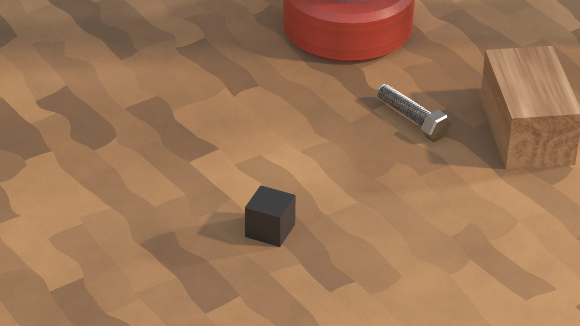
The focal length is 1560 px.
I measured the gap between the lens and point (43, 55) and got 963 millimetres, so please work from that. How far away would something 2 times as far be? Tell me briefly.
That would be 1926 millimetres.
